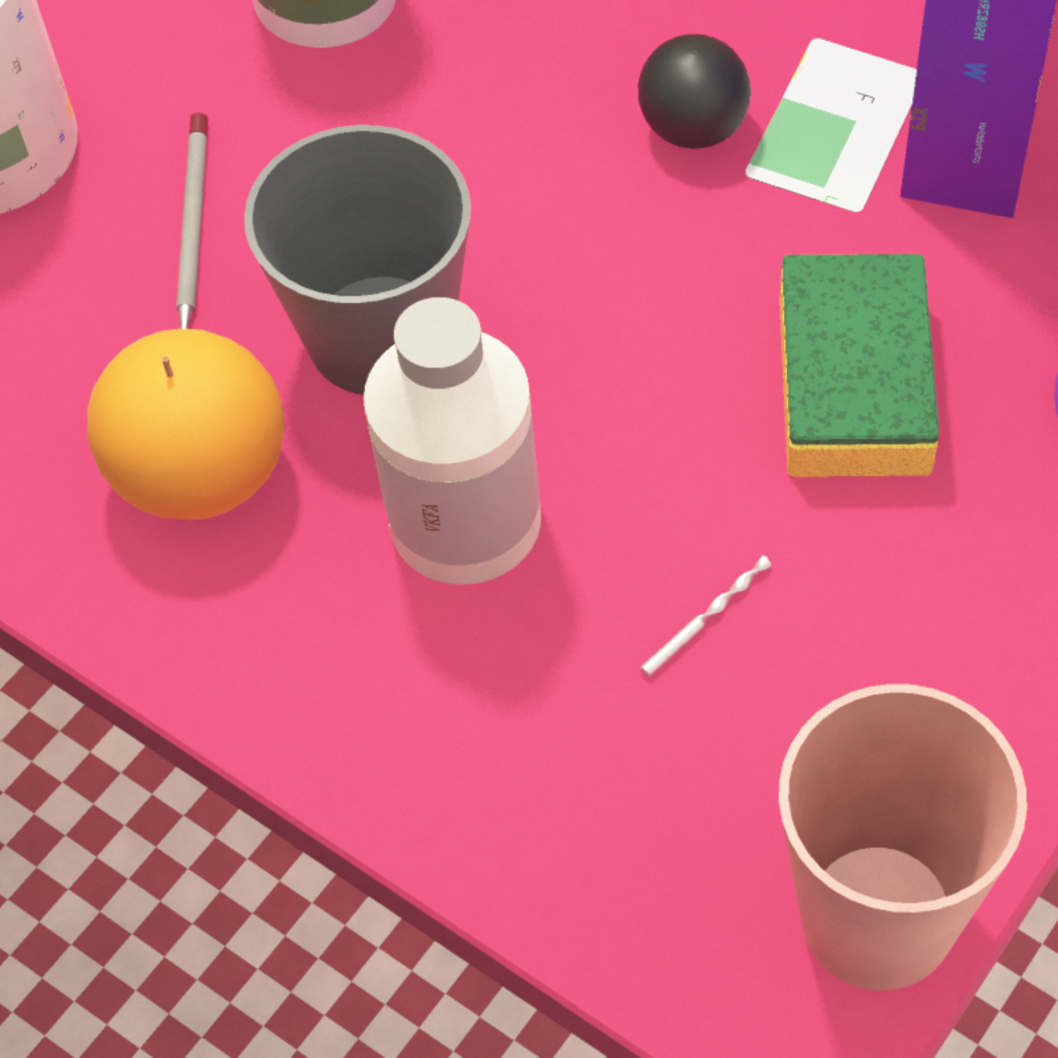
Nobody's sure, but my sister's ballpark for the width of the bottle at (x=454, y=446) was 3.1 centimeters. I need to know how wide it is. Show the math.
Depth ~ 84.8 cm
Edge pixels: (373, 450), (531, 430)
Apparent size = sqrt((531 - 373)**2 + (450 - 430)**2) = 159 px
Focal length ~ 2350 px
True size = depth * apparent size / focal length = 84.8 * 159 / 2350 = 5.7 cm
